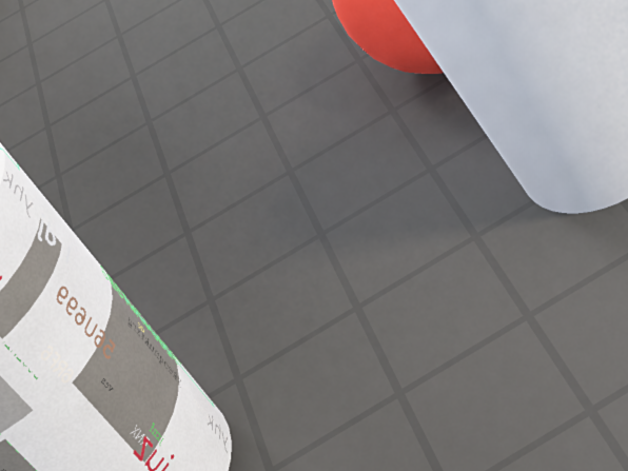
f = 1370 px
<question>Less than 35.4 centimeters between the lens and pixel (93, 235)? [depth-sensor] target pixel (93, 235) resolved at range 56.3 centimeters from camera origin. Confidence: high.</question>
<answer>no</answer>
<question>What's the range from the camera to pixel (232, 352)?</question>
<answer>47 centimeters</answer>
